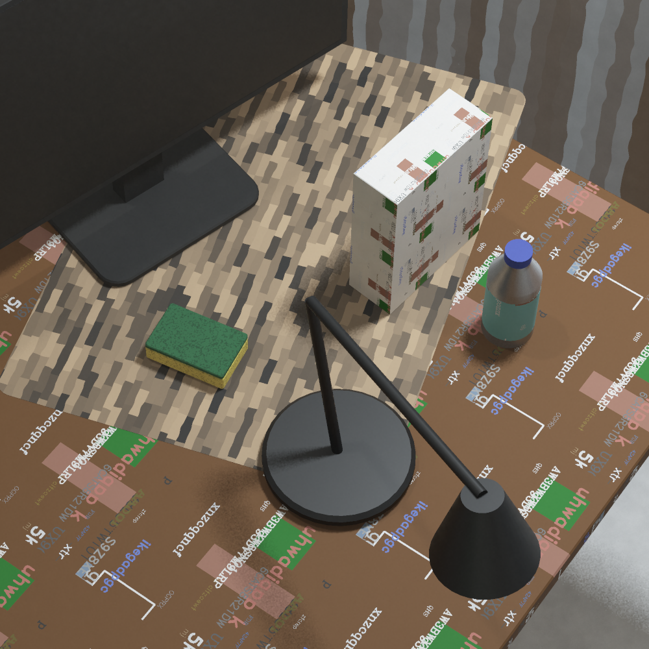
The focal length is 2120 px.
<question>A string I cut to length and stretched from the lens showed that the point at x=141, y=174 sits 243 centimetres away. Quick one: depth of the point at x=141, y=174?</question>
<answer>You said it's 243 centimetres.</answer>
